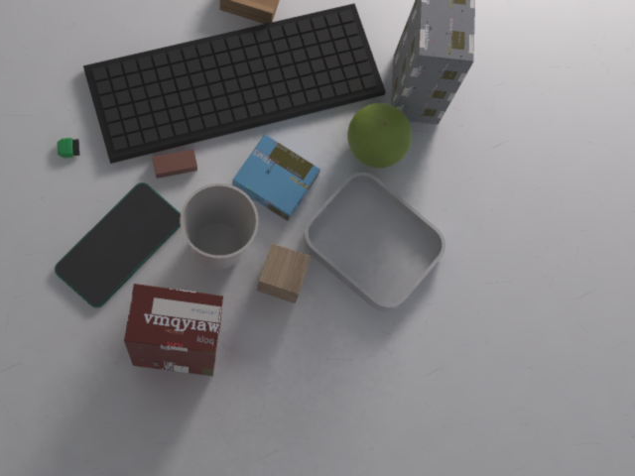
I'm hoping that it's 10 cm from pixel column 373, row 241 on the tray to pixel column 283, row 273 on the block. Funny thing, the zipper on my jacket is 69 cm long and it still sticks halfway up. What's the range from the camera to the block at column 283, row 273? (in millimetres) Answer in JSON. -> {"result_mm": 1263}
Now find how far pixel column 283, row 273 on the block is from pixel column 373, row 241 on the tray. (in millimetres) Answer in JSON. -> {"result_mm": 135}
